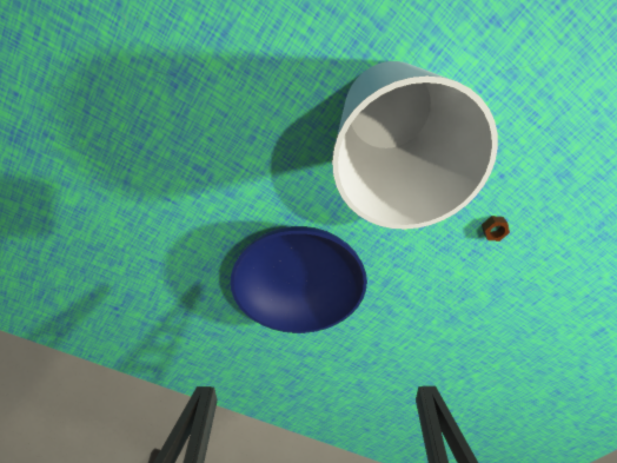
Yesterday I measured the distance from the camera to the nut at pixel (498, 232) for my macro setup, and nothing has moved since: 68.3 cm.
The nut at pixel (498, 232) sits 68.3 cm from the camera.
